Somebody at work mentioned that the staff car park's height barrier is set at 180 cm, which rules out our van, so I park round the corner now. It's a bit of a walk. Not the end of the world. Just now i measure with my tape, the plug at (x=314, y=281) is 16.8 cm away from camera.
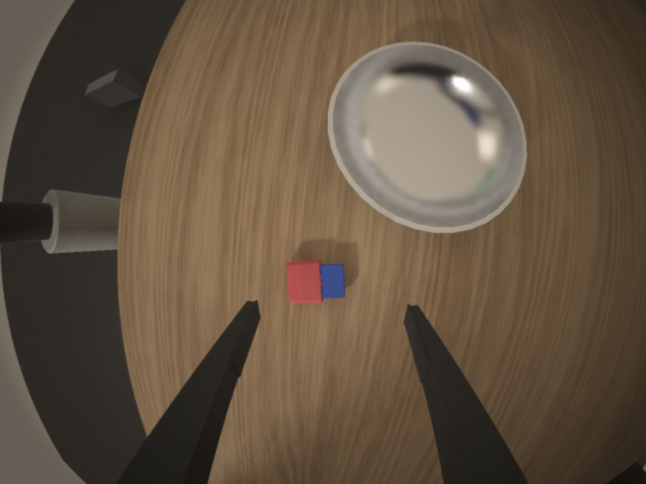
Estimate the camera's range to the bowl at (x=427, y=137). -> Approx. 16 cm
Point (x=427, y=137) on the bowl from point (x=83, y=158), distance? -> Approx. 177.2 cm
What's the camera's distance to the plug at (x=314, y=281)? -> 16.8 cm
